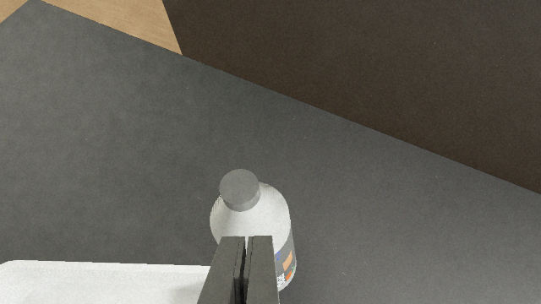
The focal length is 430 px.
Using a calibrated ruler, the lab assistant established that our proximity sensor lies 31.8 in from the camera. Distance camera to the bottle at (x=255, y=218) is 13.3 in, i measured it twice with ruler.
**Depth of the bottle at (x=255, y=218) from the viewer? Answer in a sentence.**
Measured from the camera, the bottle at (x=255, y=218) is 13.3 in away.

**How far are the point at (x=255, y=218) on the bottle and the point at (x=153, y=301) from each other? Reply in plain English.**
Straight-line distance, the point at (x=255, y=218) on the bottle to the point at (x=153, y=301): 8.1 in.

